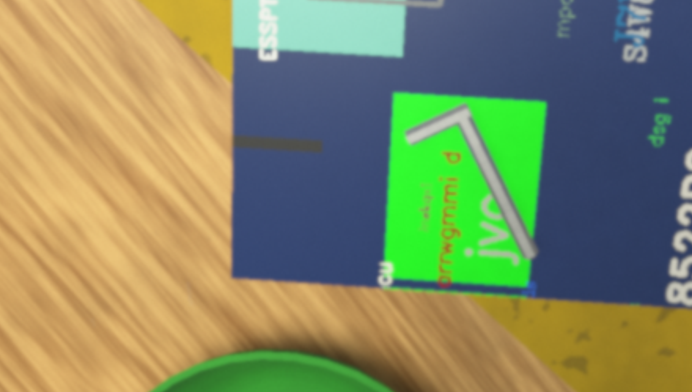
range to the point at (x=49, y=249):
41.7 centimeters
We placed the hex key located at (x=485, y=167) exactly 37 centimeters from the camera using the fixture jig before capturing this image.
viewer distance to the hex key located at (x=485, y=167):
37 centimeters
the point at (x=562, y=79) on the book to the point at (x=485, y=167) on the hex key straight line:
4.2 centimeters
